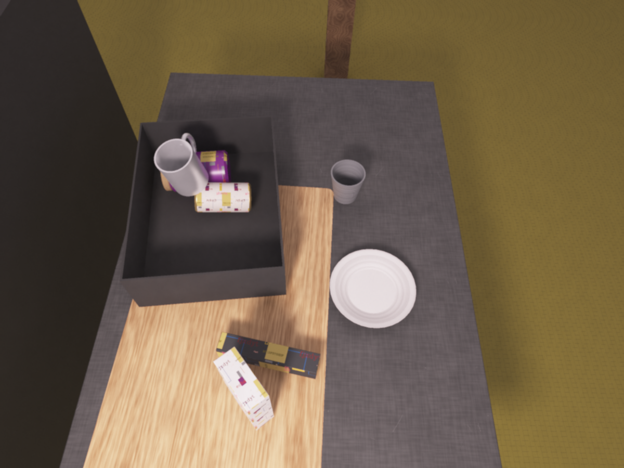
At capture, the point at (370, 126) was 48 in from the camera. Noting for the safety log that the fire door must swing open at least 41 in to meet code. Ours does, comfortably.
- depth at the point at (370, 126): 48 in
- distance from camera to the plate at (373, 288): 38 in
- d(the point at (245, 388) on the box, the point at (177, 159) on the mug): 21 in
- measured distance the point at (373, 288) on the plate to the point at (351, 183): 11 in
